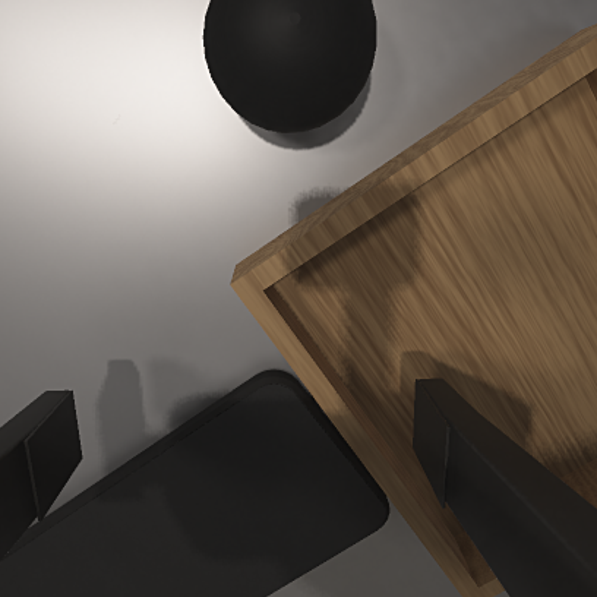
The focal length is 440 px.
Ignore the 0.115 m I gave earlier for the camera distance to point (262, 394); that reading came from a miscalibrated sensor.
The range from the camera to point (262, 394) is 0.151 m.
